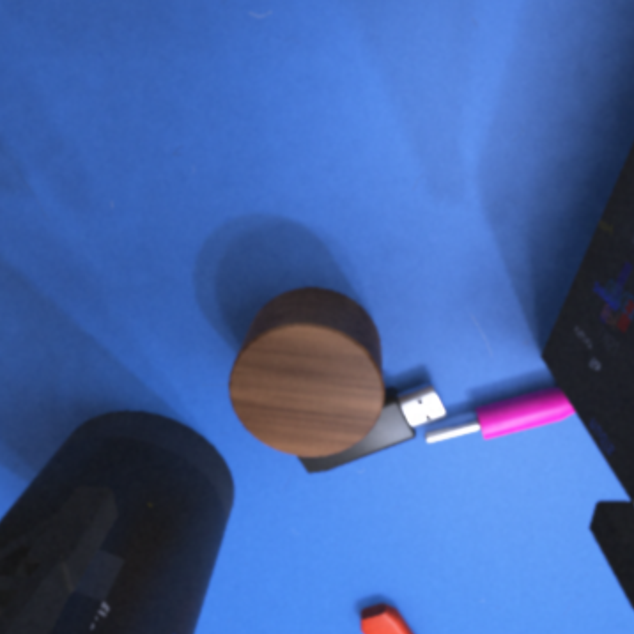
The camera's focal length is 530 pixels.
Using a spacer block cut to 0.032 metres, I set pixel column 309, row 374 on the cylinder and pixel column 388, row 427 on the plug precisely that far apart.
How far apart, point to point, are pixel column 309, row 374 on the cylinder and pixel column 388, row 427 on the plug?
0.032 metres
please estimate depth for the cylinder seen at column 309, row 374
0.109 metres
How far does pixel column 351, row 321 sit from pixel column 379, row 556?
0.086 metres
